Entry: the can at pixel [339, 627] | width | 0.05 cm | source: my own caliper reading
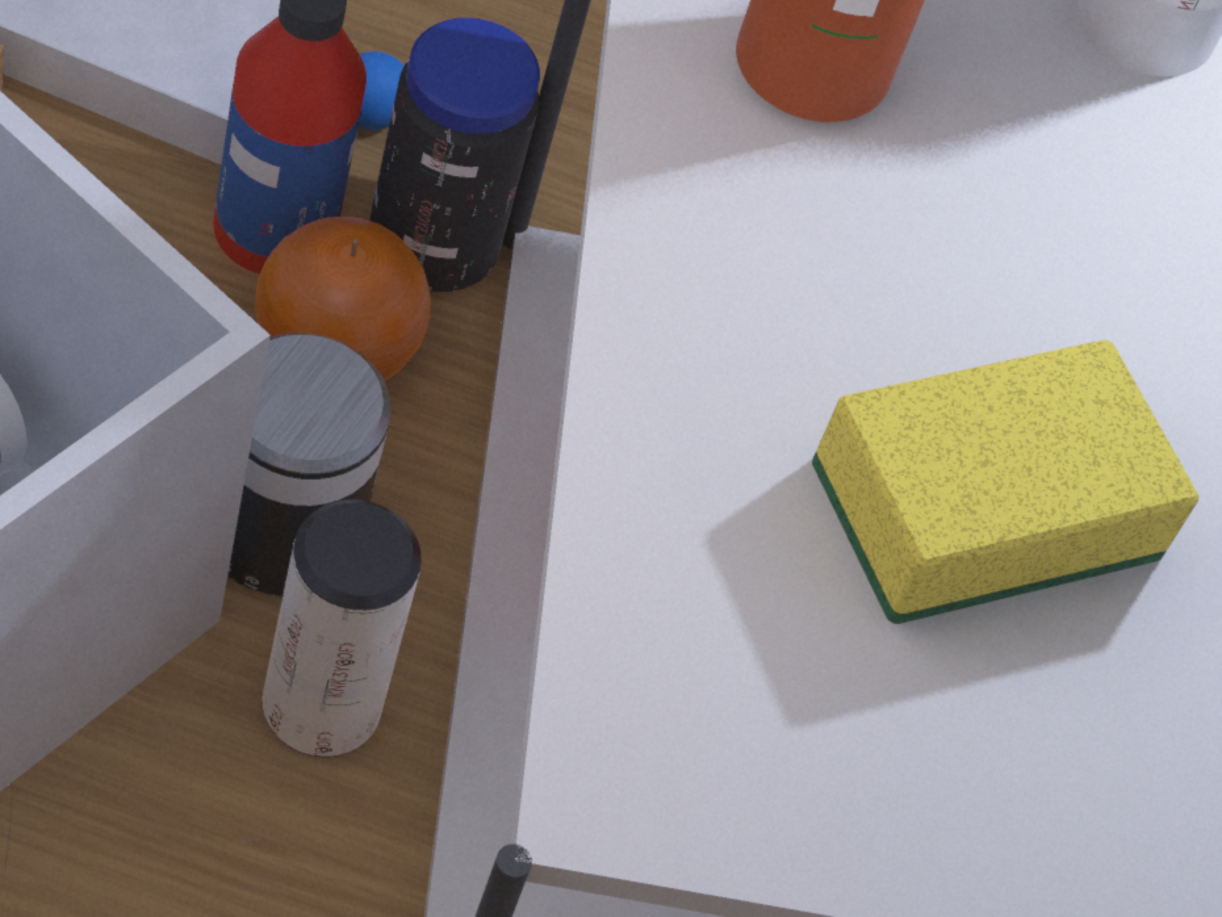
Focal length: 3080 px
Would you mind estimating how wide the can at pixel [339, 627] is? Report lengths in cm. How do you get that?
0.05 cm can't be right, so I'll go by the picture.
Distance ≈ 128.5 cm
Endpoints: (280, 612), (399, 644)
Size in pixels = √((399 − 280)² + (644 − 612)²) = 123 px
Actual size = distance × size in pixels / focal length = 128.5 × 123 / 3080 = 5.1 cm
